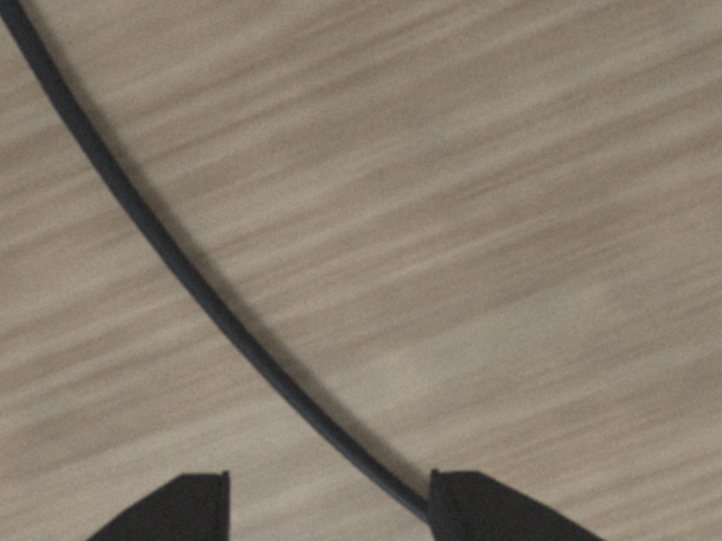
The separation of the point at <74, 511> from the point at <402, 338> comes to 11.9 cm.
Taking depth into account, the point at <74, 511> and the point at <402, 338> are 11.9 cm apart.
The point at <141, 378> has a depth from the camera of 20.6 cm.
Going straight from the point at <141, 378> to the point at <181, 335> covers 1.9 cm.
